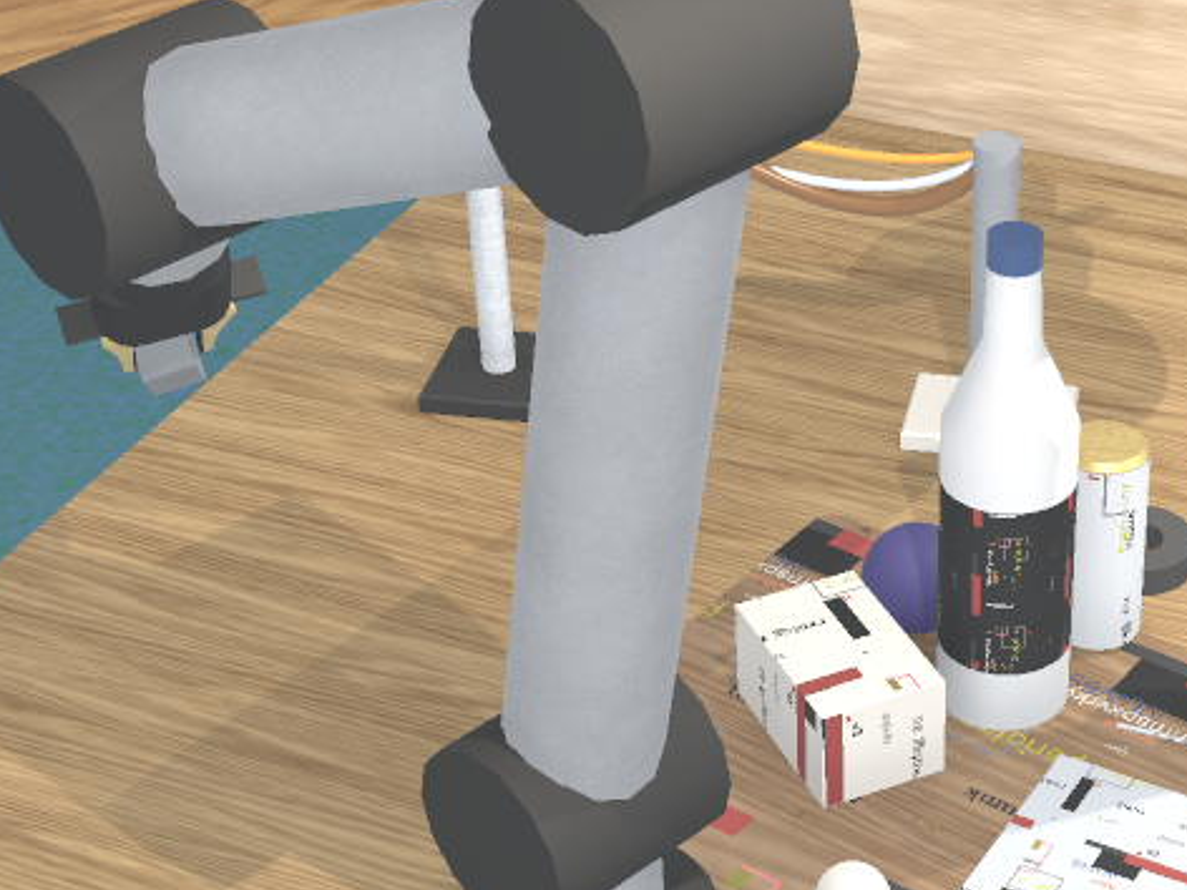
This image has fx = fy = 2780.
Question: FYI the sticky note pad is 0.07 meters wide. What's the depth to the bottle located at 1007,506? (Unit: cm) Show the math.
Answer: Real size ≈ 7.3 cm
Edge pixels: (941, 476), (1077, 476)
Size in the image = 1077 − 941 = 136 px
Depth = focal length × real size ÷ size in the image = 2780 × 7.3 ÷ 136 = 149.2 cm
